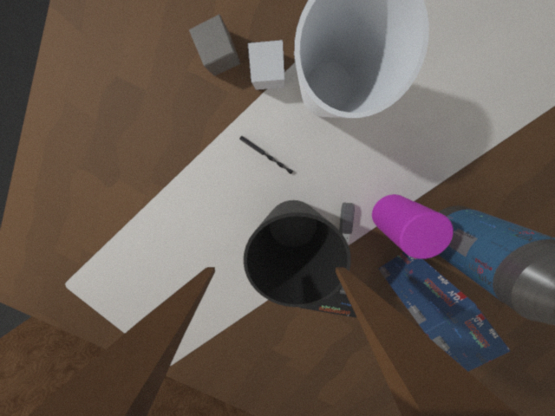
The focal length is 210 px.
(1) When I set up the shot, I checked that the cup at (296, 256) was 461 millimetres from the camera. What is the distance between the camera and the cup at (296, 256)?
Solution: 461 millimetres
